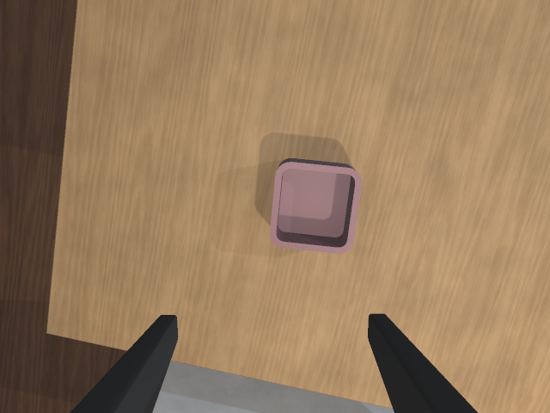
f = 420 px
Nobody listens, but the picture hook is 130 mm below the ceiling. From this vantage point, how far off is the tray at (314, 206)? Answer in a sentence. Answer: The depth of the tray at (314, 206) is 478 mm.
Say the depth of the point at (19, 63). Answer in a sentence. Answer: The camera sees the point at (19, 63) at a depth of 1087 mm.
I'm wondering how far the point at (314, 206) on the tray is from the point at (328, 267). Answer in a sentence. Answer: The distance from the point at (314, 206) on the tray to the point at (328, 267) is 77 mm.
